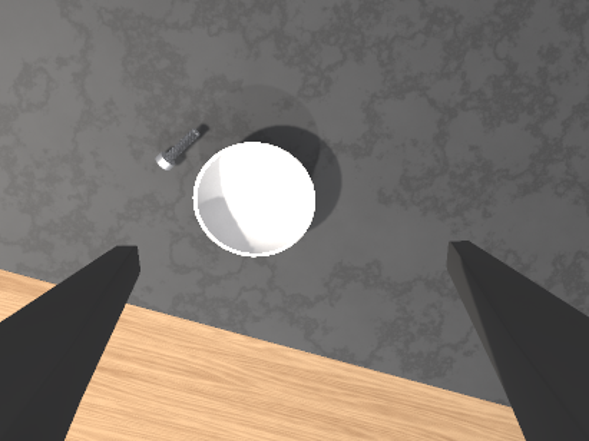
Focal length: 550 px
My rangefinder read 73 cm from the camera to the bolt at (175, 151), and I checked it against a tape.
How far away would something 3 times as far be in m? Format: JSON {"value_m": 2.19}
